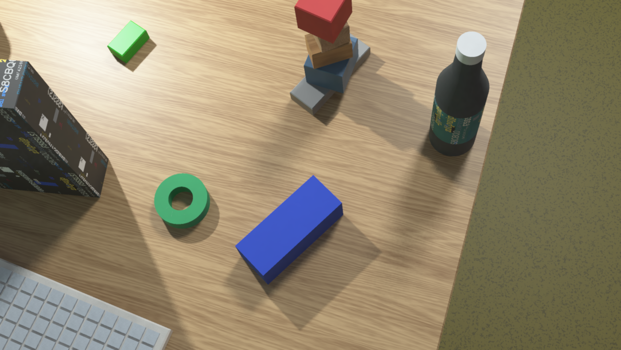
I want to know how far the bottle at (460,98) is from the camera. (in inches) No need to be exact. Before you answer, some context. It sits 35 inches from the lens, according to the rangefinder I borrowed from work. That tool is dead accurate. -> 35 inches
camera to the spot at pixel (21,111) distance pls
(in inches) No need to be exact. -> 32 inches
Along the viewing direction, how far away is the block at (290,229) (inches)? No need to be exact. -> 38 inches
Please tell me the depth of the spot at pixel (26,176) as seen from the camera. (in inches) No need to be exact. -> 39 inches
